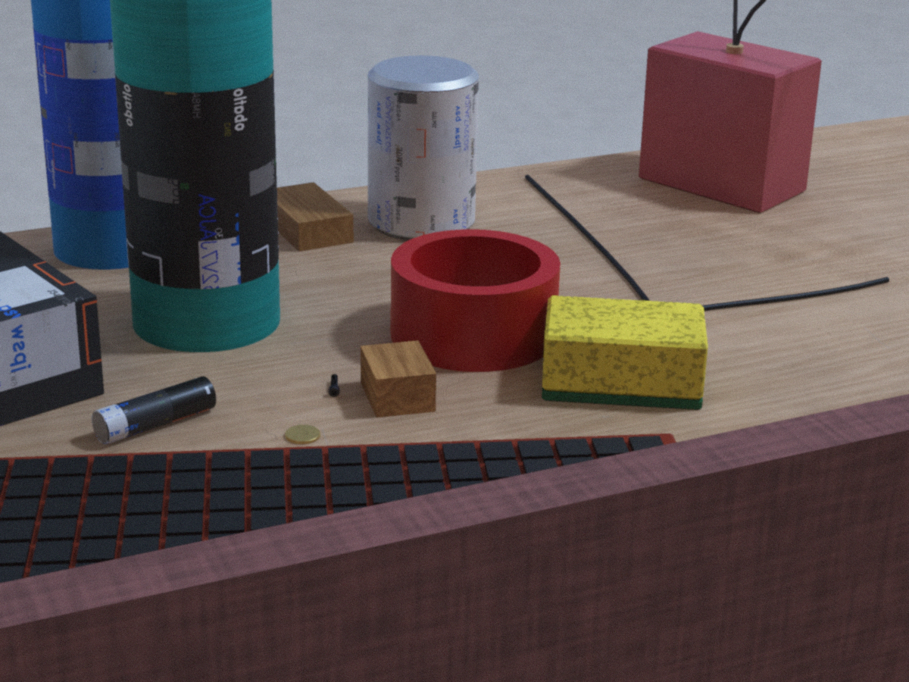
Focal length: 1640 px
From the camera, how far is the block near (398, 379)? Around 873 mm.
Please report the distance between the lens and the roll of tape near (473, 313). Around 915 mm.
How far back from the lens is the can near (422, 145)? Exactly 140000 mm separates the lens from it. I think there's been a mix-up: it looks like 1074 mm, not 140000 mm.
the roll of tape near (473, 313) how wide Around 91 mm.
